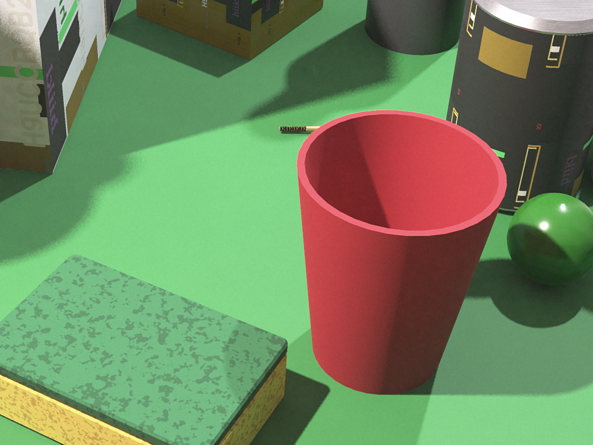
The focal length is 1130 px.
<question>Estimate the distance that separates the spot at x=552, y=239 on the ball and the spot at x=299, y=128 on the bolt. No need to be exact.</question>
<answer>7 inches.</answer>
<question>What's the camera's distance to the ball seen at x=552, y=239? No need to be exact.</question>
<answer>20 inches.</answer>
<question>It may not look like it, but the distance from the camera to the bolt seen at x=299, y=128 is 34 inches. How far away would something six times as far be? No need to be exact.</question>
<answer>204 inches.</answer>
